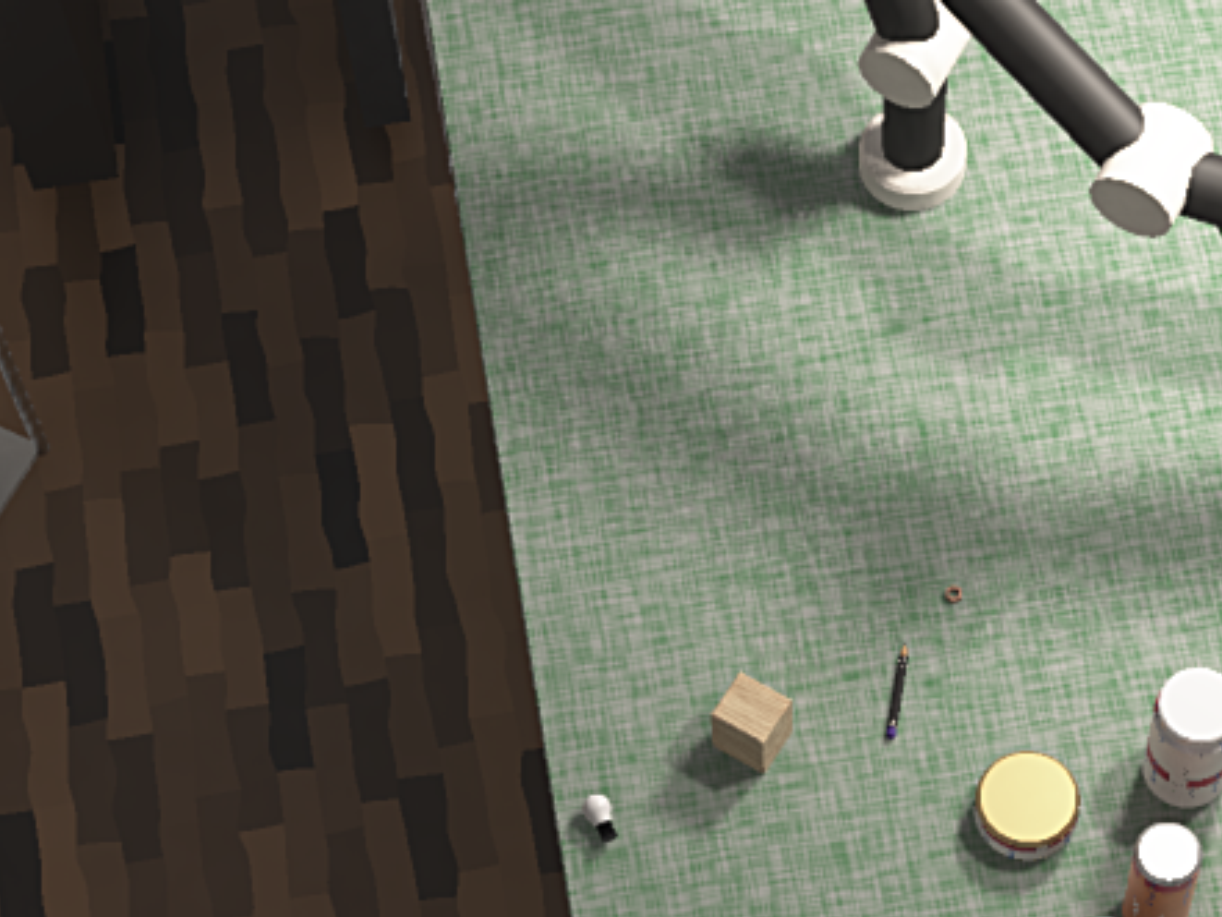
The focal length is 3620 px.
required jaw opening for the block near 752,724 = 0.07 m
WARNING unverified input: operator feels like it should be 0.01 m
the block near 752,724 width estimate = 0.07 m
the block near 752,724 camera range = 2.92 m
